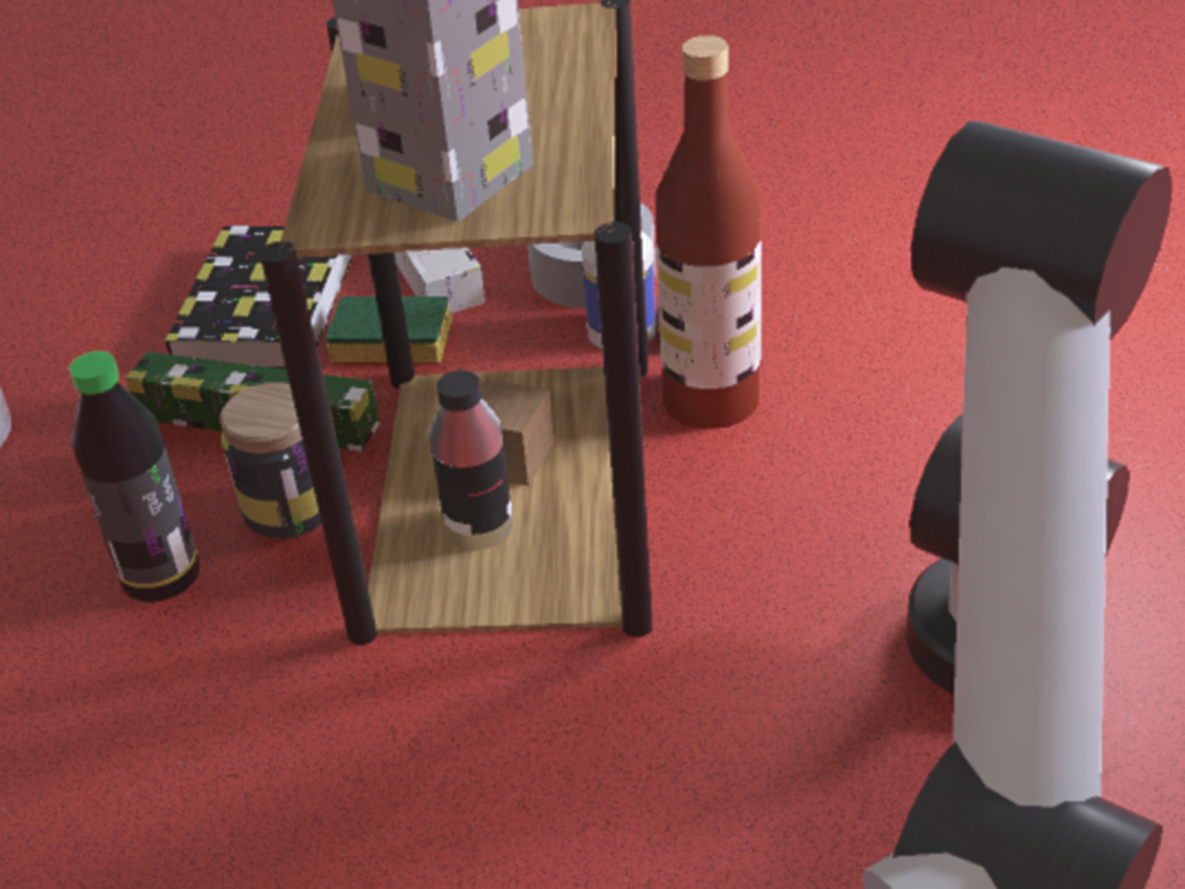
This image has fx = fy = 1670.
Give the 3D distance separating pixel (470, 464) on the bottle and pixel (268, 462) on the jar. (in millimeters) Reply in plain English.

Estimated: 150 millimeters.

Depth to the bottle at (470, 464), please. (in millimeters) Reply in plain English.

That's 1157 millimeters.

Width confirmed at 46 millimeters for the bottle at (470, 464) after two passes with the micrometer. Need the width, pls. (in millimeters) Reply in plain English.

46 millimeters wide.

